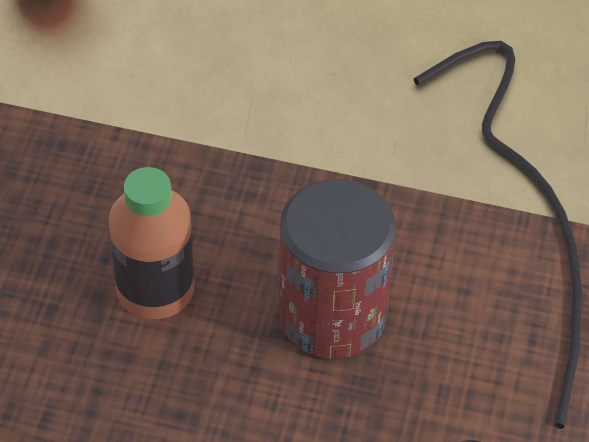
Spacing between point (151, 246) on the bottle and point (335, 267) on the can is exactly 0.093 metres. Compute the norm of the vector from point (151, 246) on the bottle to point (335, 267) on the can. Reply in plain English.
The stated value is 0.093 metres.
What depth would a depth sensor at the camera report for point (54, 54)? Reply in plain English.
1.037 metres from the camera.
